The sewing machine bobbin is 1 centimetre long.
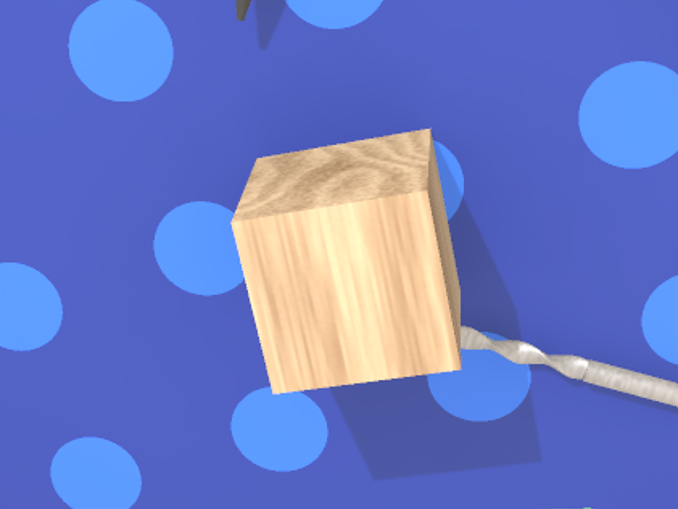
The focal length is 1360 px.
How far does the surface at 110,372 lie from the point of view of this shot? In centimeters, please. 24.3 centimetres
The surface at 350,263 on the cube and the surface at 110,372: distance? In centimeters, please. 6.4 centimetres
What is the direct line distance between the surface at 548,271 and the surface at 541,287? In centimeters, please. 0.3 centimetres
